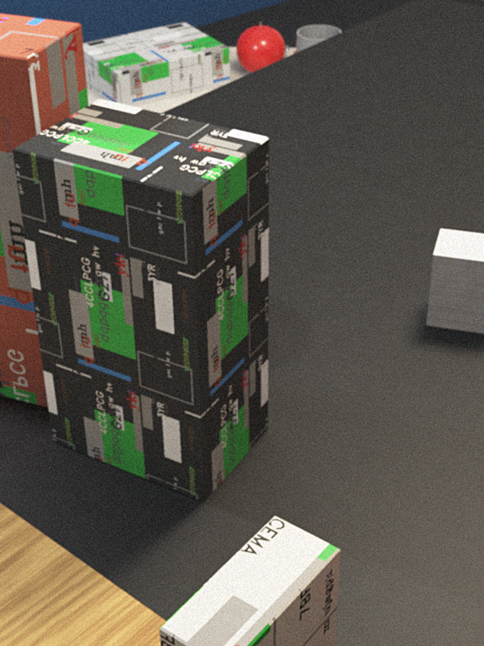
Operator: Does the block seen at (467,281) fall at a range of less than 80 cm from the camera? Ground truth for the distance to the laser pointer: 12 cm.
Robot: yes
